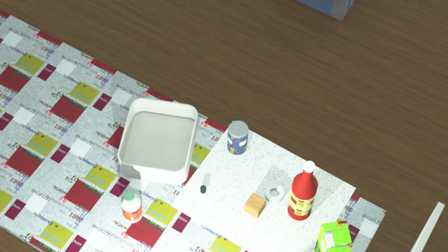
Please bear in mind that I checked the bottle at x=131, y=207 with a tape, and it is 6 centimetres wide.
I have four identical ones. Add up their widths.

24 centimetres

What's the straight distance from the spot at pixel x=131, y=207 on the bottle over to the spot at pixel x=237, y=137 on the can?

about 41 centimetres

